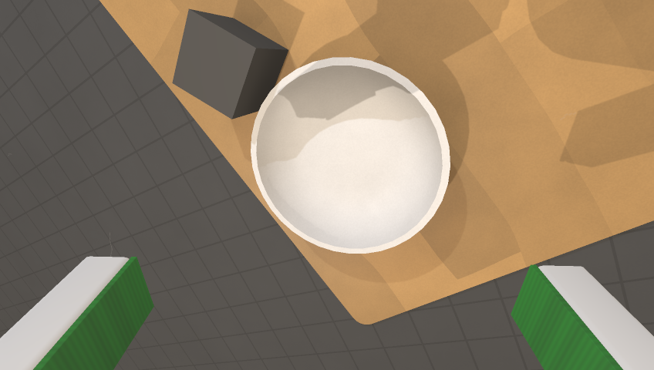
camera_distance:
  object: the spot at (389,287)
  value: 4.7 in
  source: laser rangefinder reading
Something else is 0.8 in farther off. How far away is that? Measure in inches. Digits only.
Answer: 5.5
